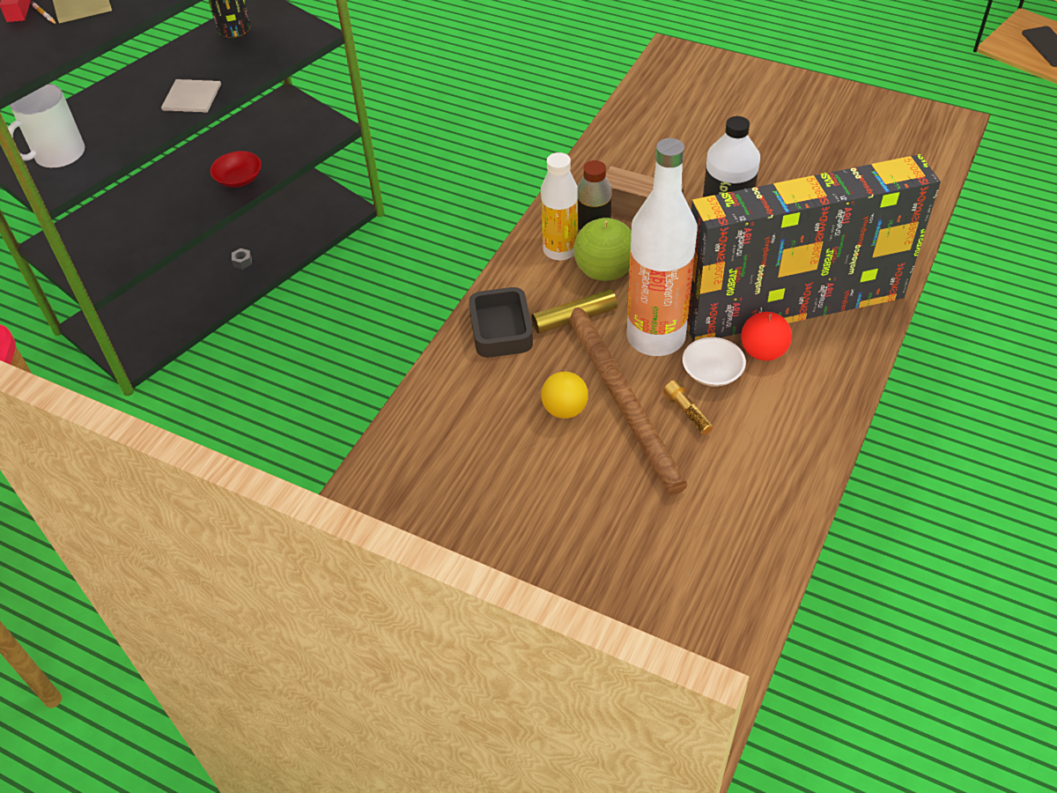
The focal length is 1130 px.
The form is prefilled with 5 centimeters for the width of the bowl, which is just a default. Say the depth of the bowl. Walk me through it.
Physical size ~ 7.6 cm
Edges: (683, 362), (744, 362)
Size in the image = 744 - 683 = 61 px
Depth = focal length * physical size / size in the image = 1130 * 7.6 / 61 = 140.8 cm
